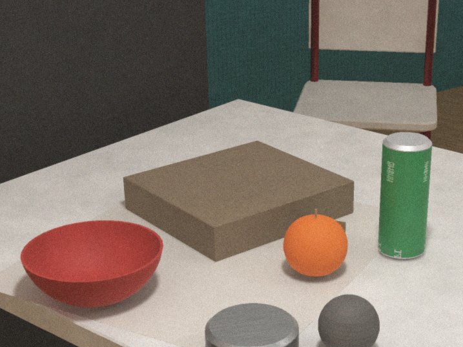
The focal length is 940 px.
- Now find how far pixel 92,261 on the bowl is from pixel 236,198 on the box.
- approximately 183 mm
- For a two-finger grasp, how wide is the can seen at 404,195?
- approximately 51 mm
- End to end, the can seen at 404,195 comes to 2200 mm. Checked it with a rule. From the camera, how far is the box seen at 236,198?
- approximately 1092 mm
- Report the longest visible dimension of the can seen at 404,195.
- Roughly 140 mm. The 2200 mm figure must have the wrong number or unit.
